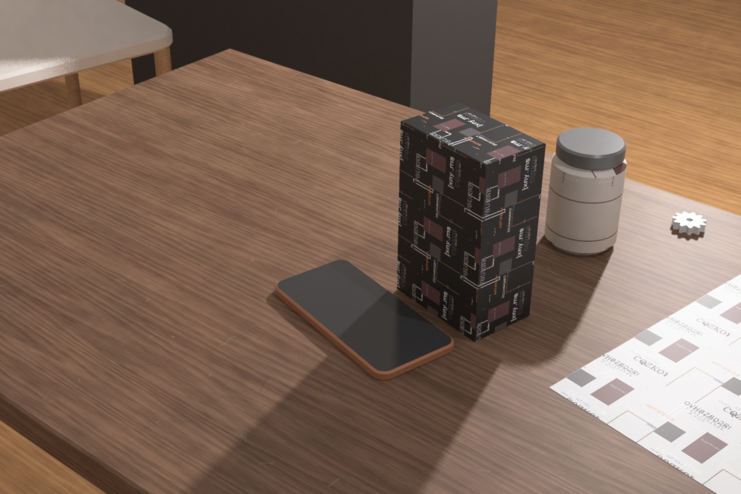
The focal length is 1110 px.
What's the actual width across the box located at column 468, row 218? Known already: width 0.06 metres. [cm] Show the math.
Real size = 6.0 cm, as given
Answer: 6.0 cm
